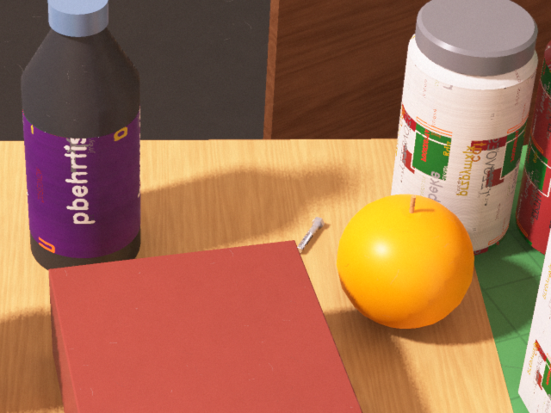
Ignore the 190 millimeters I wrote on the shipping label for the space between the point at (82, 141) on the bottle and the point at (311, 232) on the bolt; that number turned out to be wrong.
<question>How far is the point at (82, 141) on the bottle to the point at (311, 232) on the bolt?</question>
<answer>Roughly 157 millimeters.</answer>
